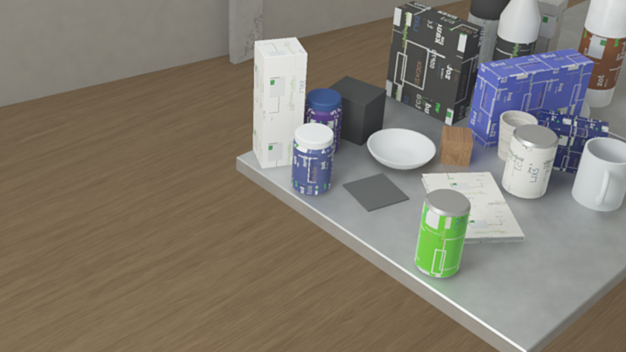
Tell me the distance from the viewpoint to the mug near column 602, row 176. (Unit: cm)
132.3 cm
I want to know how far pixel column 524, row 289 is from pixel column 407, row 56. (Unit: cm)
57.3 cm
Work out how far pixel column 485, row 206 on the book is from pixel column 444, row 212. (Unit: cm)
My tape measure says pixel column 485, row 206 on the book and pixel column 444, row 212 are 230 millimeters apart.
23 cm
